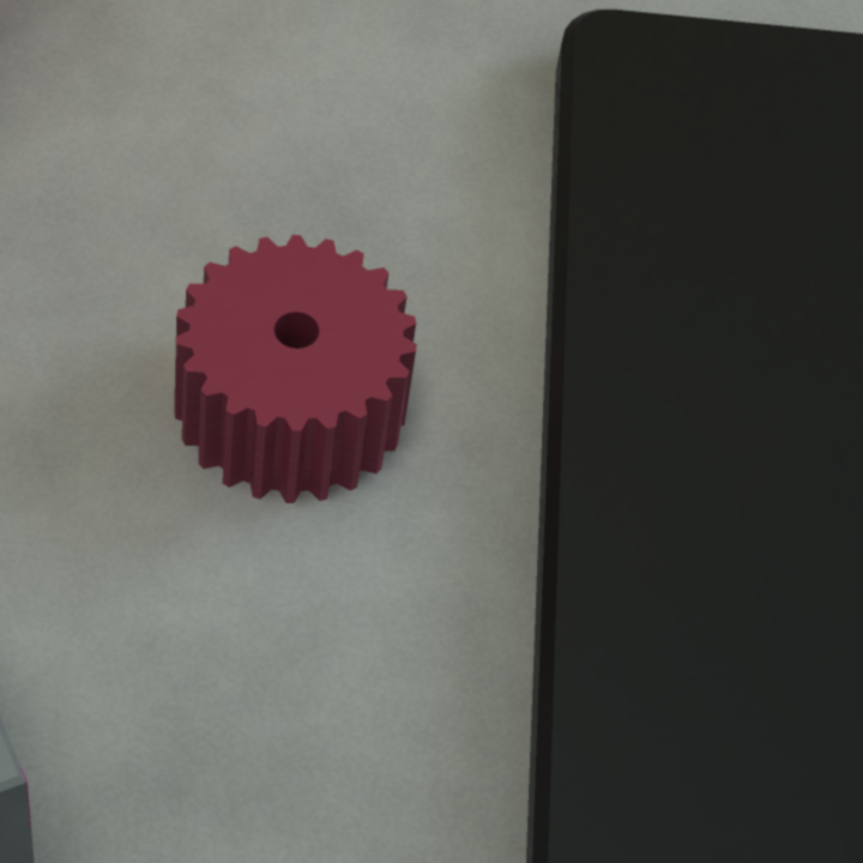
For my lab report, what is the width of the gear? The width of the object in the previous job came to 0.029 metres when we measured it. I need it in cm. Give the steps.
Distance from the camera ≈ 39.4 cm
Edge pixels: (175, 366), (412, 371)
Size in pixels = sqrt((412 - 175)^2 + (371 - 366)^2) = 237 px
Focal length ≈ 2550 px
Actual size = distance from the camera * size in pixels / focal length = 39.4 * 237 / 2550 = 3.7 cm
